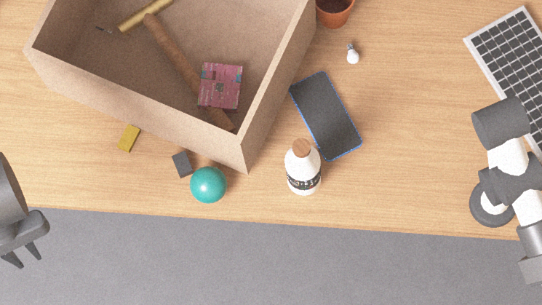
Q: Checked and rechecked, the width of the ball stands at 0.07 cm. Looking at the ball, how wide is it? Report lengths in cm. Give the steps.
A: 0.07 cm can't be right, so I'll go by the picture.
Distance ≈ 238.0 cm
Edges: (191, 193), (225, 176)
Size in pixels = √((225 - 191)² + (193 - 176)²) = 38 px
Focal length ≈ 1370 px
Real size = distance × size in pixels / focal length = 238.0 × 38 / 1370 = 6.6 cm
